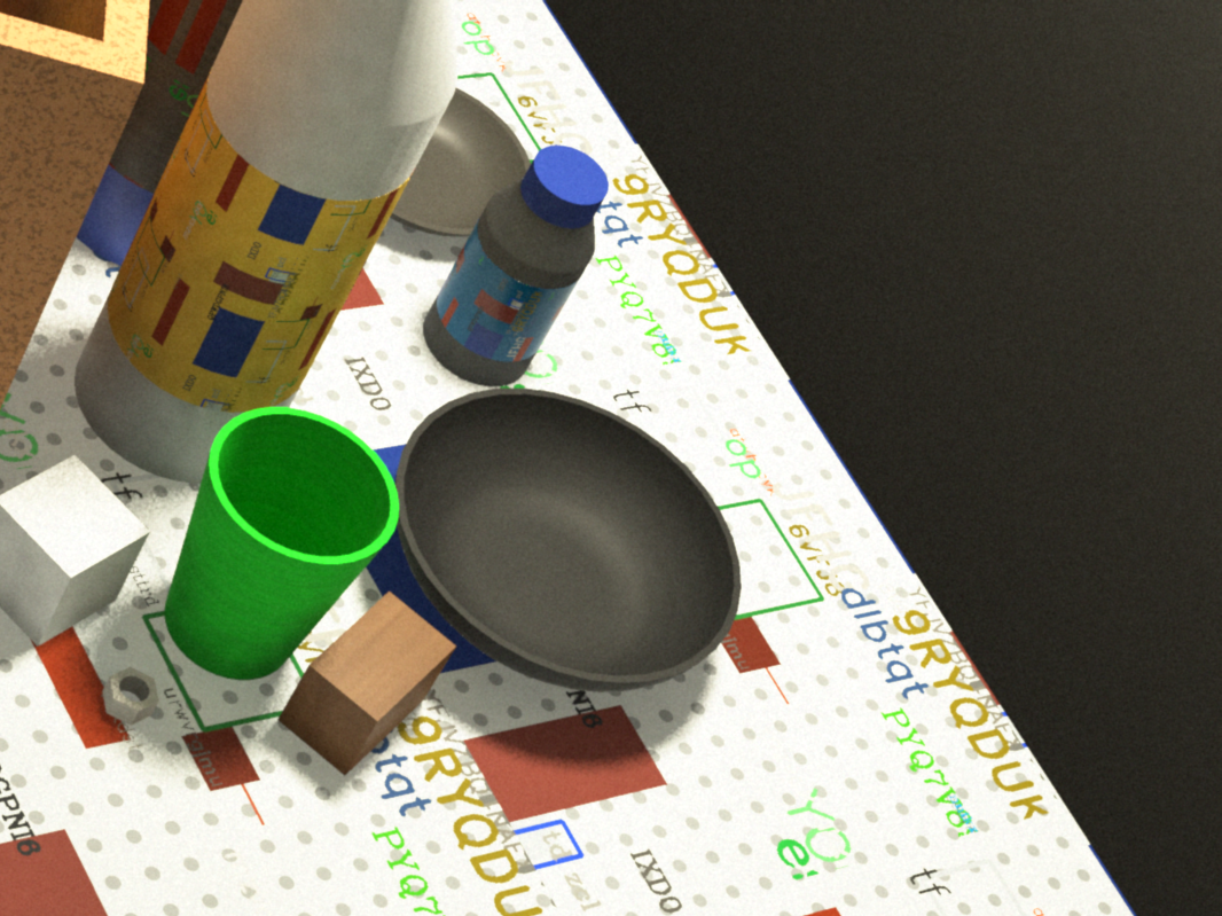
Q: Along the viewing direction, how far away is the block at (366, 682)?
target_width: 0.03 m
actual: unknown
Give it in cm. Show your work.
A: Physical size ≈ 3.6 cm
Opposite edges: (330, 645), (403, 718)
Size in the image = √((403 - 330)² + (718 - 645)²) = 103 px
Focal length ≈ 3820 px
Distance = focal length · physical size / size in the image = 3820 · 3.6 / 103 = 133.5 cm
